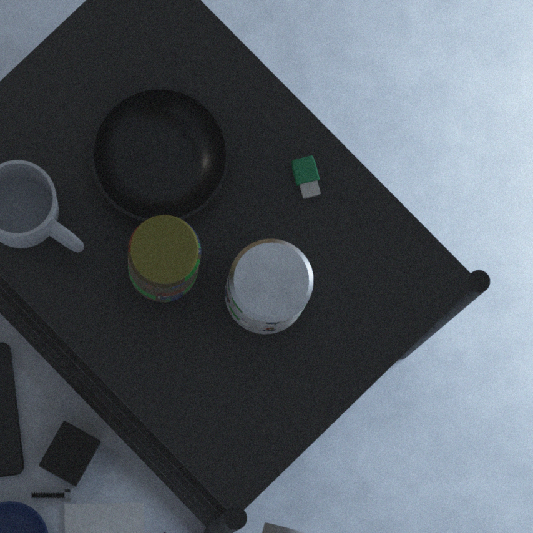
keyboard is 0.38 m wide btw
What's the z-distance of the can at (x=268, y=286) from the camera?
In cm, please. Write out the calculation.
True size ≈ 7.2 cm
Edges: (231, 267), (305, 304)
Size in the image = √((305 − 231)² + (304 − 267)²) = 83 px
Focal length ≈ 2500 px
Depth = focal length × true size ÷ size in the image = 2500 × 7.2 ÷ 83 = 216.9 cm
